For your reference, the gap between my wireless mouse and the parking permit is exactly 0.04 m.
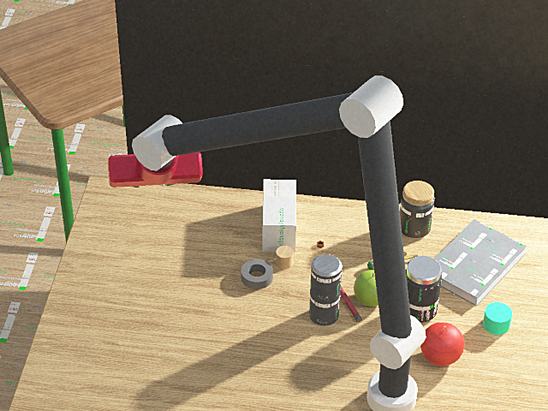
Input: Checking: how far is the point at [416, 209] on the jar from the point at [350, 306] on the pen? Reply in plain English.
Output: The vector from the point at [416, 209] on the jar to the point at [350, 306] on the pen has a length of 0.23 m.
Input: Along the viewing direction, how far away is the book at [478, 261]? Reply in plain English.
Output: The book at [478, 261] sits 2.5 m from the camera.
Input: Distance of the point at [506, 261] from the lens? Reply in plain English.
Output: Relative to the camera, the point at [506, 261] sits at a depth of 2.5 m.
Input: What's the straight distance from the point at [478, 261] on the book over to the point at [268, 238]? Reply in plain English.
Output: The direct distance between the point at [478, 261] on the book and the point at [268, 238] works out to 0.39 m.
